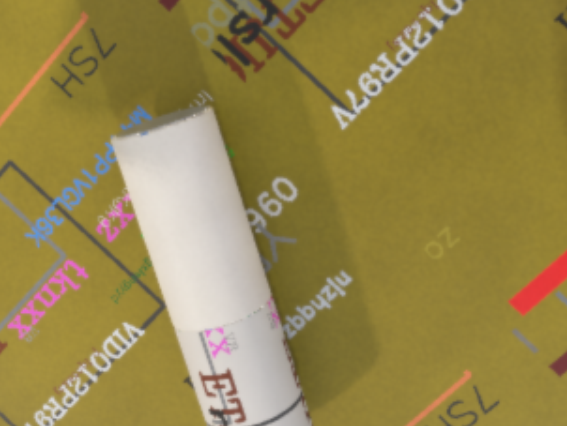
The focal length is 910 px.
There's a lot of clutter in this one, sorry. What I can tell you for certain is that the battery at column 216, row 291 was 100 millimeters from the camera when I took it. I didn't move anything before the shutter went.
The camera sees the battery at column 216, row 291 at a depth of 100 millimeters.
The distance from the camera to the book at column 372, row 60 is 102 millimeters.
